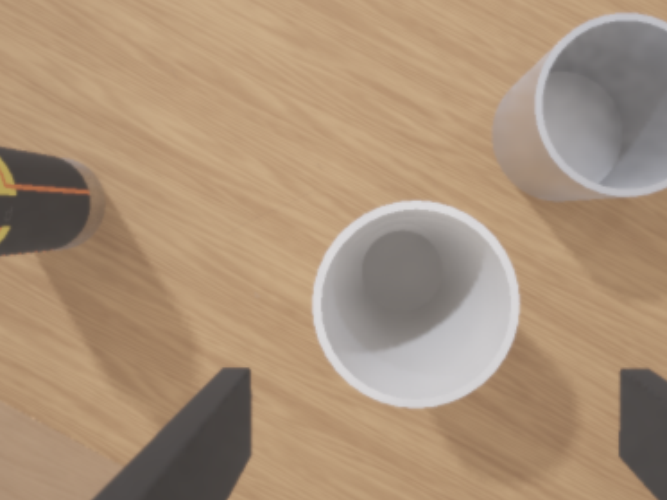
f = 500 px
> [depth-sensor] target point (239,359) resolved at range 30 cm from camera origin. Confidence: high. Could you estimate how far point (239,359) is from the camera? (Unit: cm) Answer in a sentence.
It's 30 cm, as stated.
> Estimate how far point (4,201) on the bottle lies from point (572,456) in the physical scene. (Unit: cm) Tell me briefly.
Straight line: 31.5 cm.
